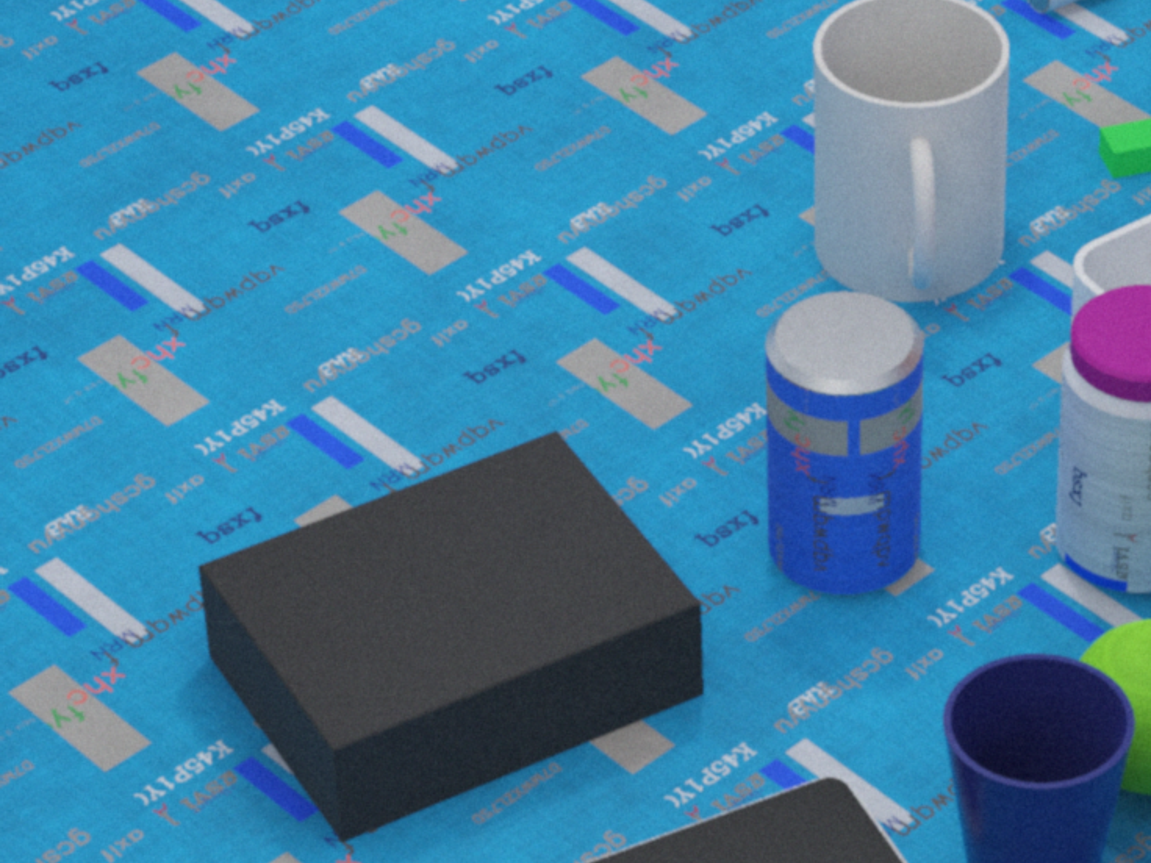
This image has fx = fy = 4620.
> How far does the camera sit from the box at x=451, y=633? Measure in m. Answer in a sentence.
That's 1.89 meters.
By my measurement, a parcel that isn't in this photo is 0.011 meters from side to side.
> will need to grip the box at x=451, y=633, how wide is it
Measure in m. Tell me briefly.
The box at x=451, y=633: about 0.18 meters.
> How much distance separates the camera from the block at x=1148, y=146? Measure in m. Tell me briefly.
Depth: 2.21 meters.
